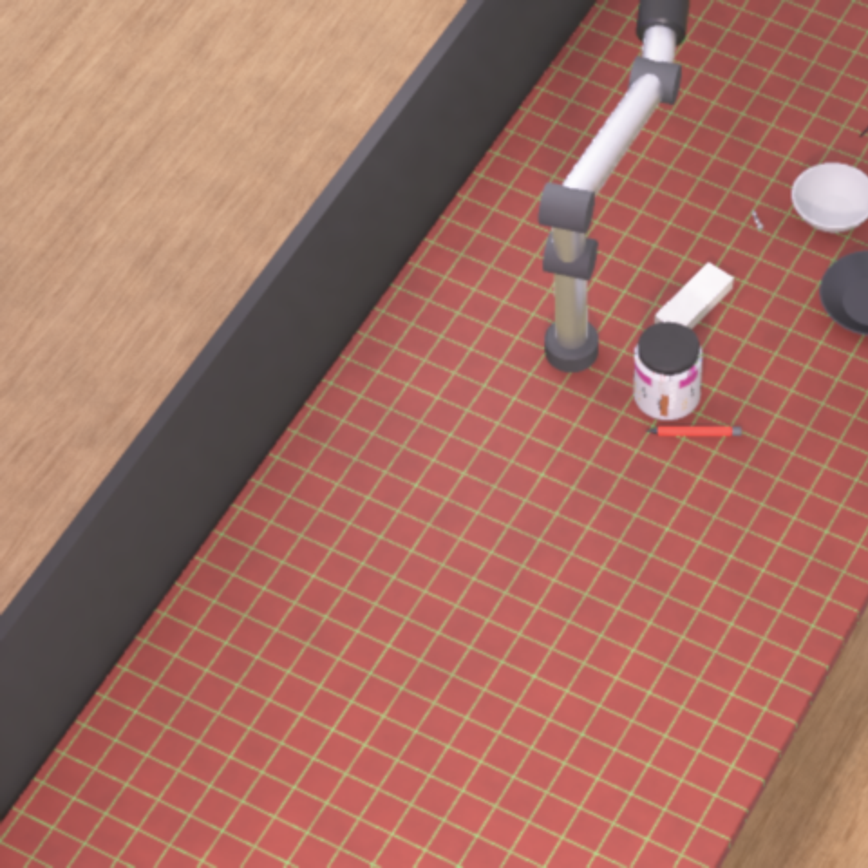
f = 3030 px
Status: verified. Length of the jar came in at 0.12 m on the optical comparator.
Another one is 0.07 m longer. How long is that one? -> 0.19 m.
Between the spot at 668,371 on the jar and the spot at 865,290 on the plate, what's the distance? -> 0.34 m.
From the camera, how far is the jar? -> 3.66 m.
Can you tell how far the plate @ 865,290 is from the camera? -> 3.86 m.
